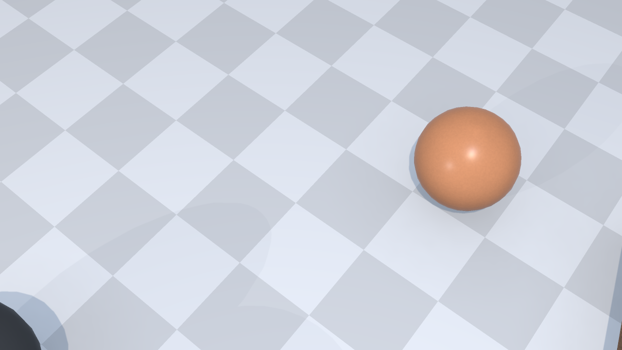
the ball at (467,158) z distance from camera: 252 mm
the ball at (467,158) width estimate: 41 mm
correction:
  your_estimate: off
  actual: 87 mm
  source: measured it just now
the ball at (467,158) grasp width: 87 mm
